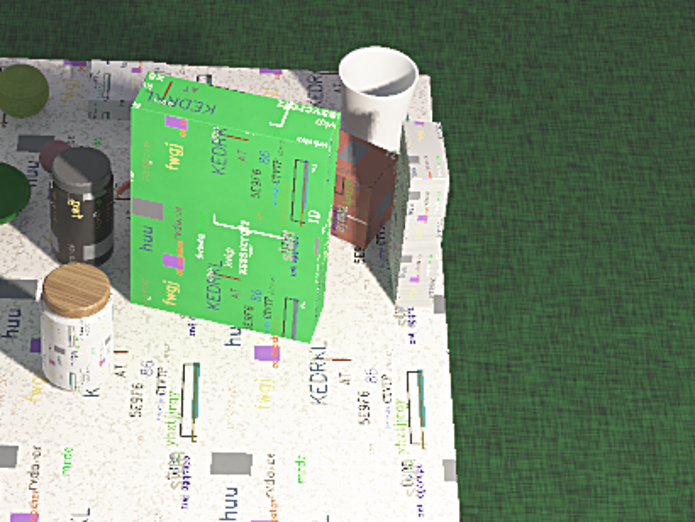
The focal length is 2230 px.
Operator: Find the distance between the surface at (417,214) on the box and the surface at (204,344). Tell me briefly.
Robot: 0.9 feet
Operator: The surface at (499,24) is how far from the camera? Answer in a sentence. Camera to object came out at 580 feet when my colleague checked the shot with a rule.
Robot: It looks closer to 13.6 feet, so I'd double-check that 580 feet.
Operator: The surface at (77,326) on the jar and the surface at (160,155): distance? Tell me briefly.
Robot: ~0.6 feet
